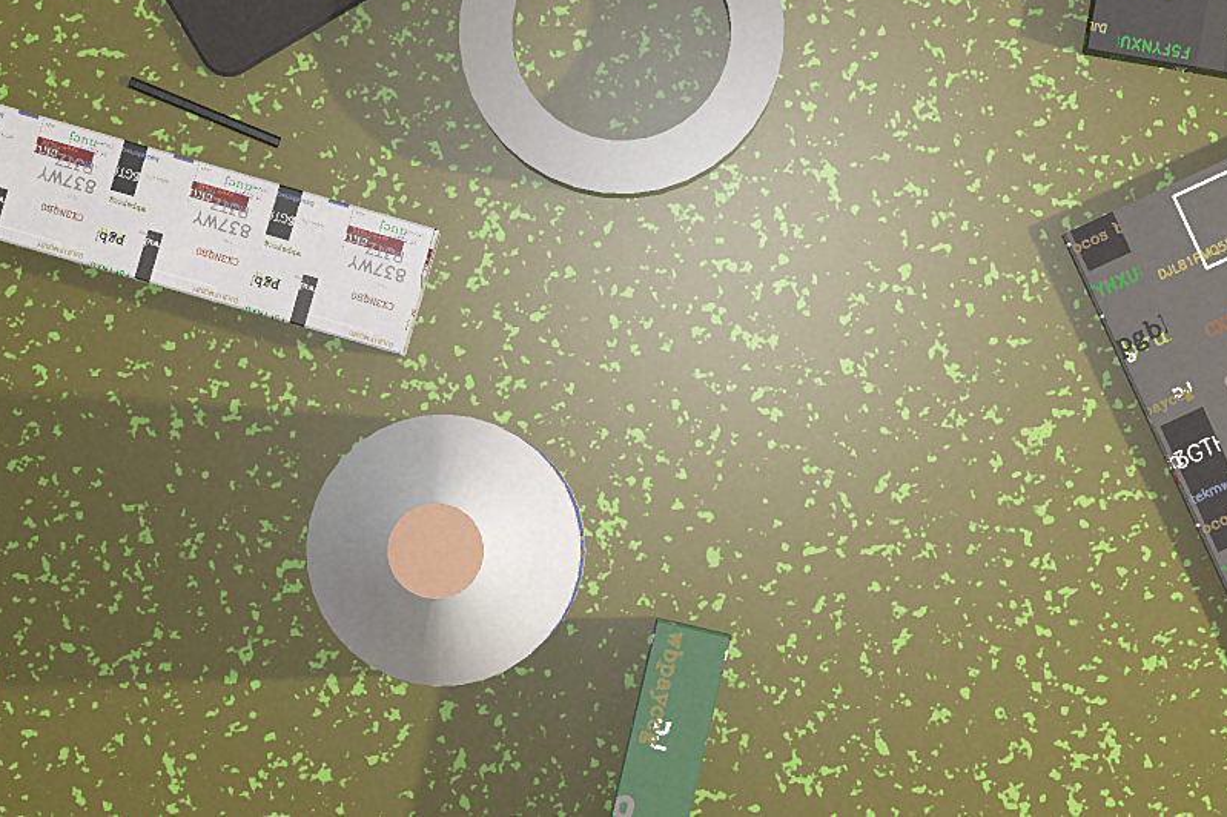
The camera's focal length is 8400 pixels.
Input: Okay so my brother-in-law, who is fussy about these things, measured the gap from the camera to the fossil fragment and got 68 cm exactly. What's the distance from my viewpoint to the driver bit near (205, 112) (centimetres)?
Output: 295cm.
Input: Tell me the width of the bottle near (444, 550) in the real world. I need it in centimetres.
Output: 9cm.
